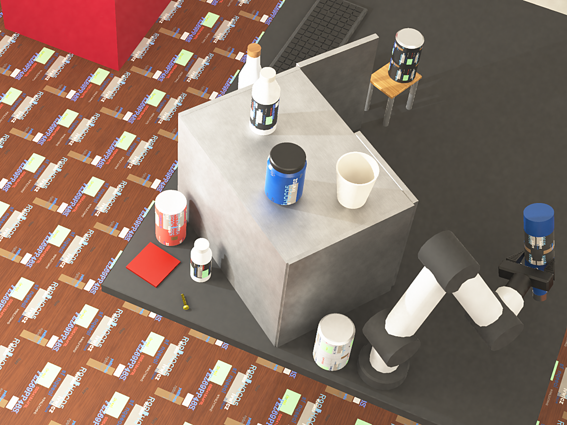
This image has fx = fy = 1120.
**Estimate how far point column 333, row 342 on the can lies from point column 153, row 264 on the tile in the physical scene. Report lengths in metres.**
0.45m.

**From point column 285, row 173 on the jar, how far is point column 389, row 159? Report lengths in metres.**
0.62m.

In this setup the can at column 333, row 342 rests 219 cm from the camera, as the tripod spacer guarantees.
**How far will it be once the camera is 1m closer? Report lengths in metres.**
1.19m.

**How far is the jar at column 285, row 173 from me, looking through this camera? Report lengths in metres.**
2.06m.

